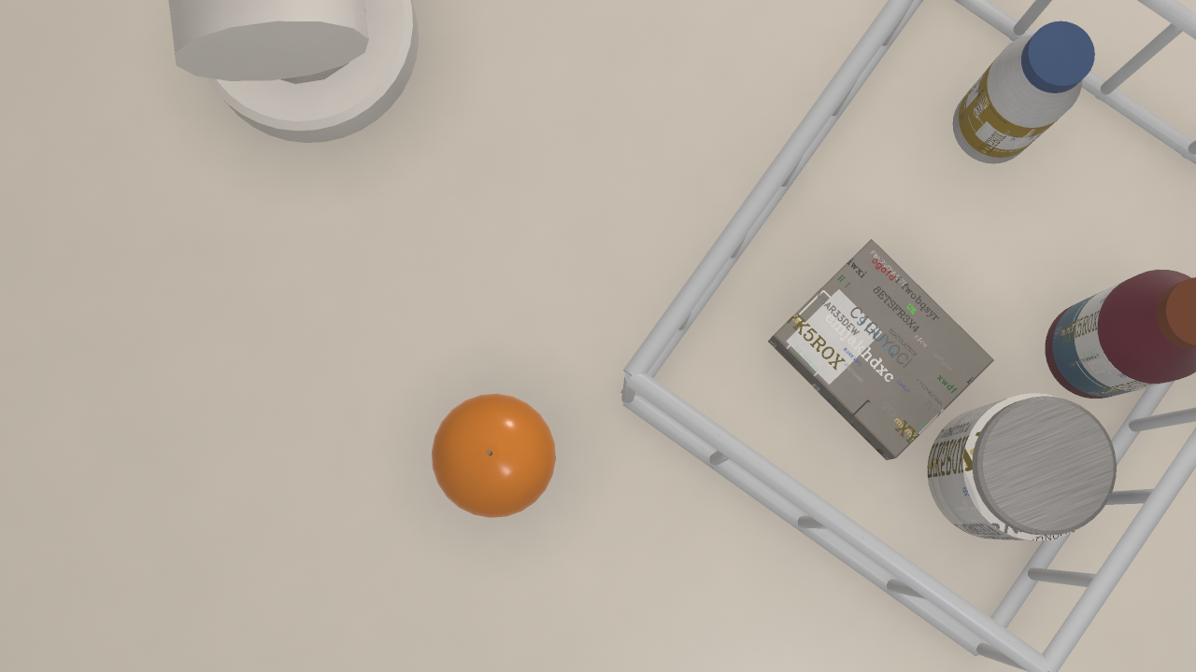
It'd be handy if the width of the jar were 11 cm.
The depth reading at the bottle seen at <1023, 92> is 77.3 cm.
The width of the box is 8.7 cm.
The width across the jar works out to 6.8 cm.
